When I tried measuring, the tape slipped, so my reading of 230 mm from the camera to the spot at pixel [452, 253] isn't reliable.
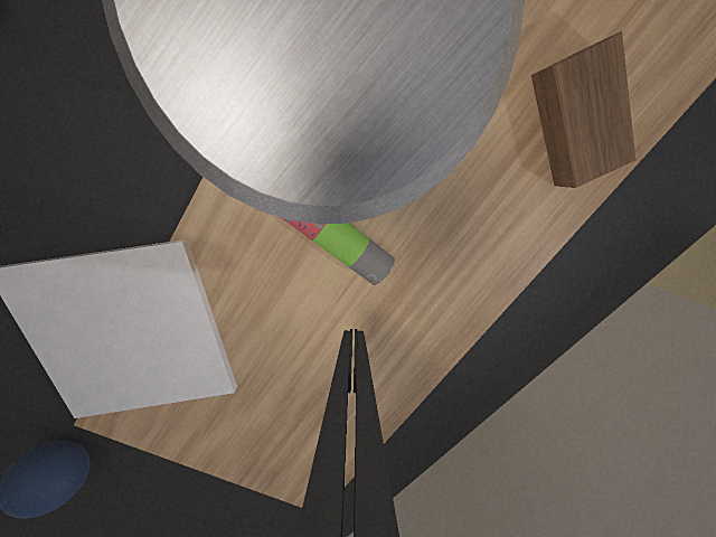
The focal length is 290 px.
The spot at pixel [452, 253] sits 188 mm from the camera.
